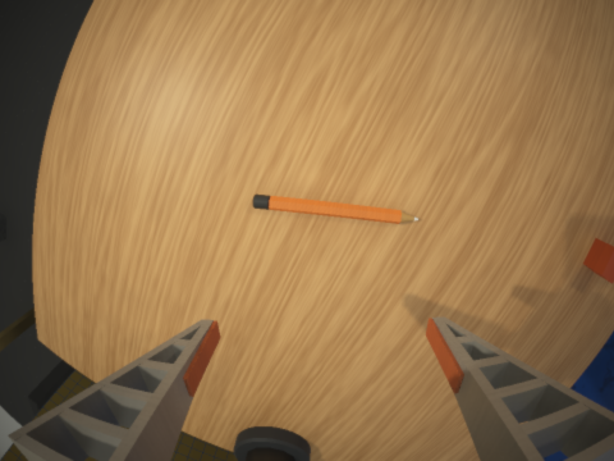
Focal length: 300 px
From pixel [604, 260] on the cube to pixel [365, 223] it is 24 cm.
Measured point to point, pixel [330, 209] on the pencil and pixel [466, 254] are 11.5 cm apart.
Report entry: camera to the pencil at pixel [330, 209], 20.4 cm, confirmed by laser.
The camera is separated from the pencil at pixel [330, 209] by 20.4 cm.
